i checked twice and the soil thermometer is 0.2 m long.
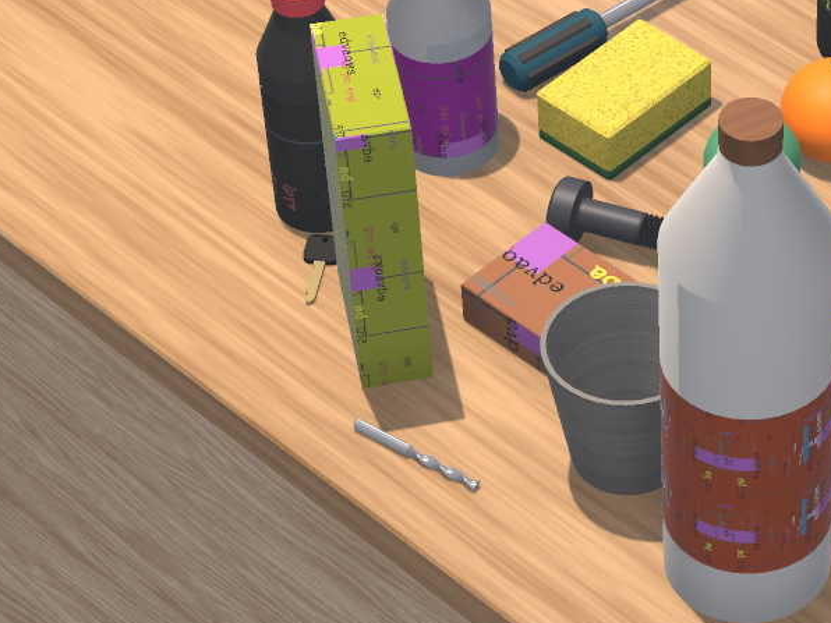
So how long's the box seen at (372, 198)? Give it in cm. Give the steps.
Distance ≈ 181.7 cm
Edge pixels: (354, 18), (395, 382)
Span in the image = √((395 - 354)² + (382 - 18)²) = 366 px
Focal length ≈ 3370 px
Physical span = distance · span in the image / focal length = 181.7 · 366 / 3370 = 19.7 cm
